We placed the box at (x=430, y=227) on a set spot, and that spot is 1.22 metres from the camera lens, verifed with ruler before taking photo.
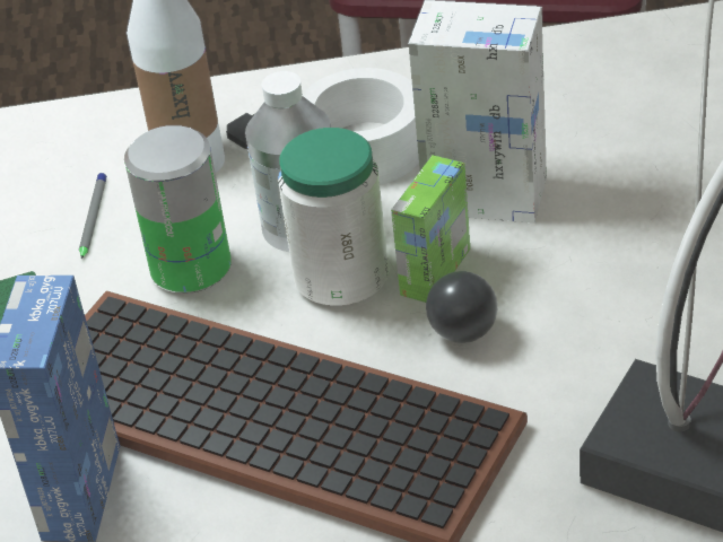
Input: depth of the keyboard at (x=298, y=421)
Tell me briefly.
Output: The depth is 1.16 metres.
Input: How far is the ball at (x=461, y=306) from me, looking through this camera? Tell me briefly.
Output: 1.19 metres.
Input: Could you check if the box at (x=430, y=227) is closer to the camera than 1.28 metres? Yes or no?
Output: yes
